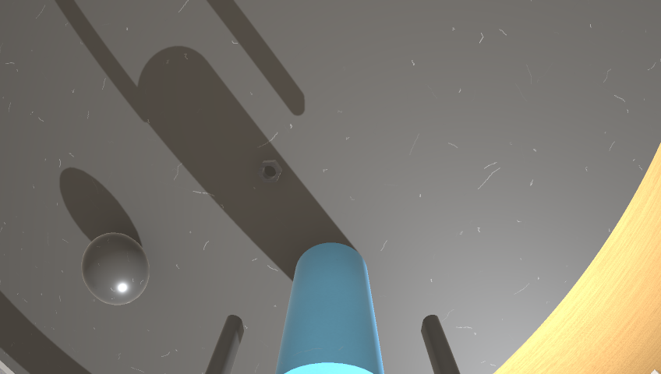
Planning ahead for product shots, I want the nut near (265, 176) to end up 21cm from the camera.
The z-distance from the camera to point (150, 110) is 15cm.
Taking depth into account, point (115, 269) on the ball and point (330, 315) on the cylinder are 11cm apart.
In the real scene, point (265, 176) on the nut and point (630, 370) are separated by 267cm, point to point.
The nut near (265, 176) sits 15cm from the camera.
